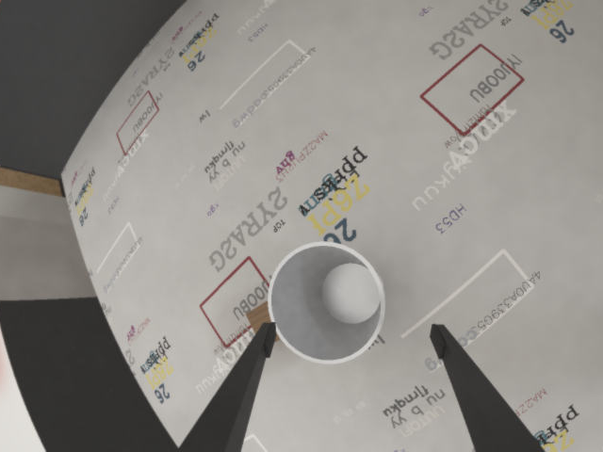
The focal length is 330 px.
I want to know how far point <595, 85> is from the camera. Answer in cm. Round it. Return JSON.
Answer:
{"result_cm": 21}
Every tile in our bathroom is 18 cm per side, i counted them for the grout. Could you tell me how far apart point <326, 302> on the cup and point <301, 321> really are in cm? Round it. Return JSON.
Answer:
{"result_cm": 5}
